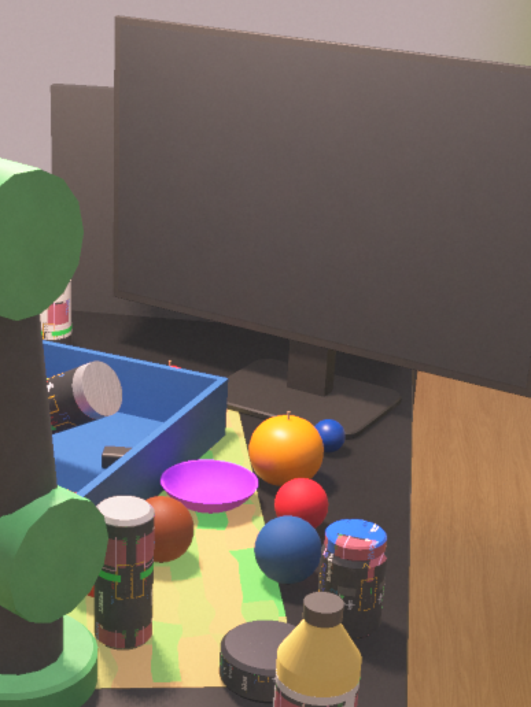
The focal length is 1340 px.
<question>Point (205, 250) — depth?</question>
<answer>Its depth is about 175 centimetres.</answer>
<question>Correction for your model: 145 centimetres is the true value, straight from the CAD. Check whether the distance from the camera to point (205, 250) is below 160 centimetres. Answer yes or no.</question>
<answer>Yes.</answer>
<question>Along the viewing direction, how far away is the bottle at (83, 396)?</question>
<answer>It's 117 centimetres away.</answer>
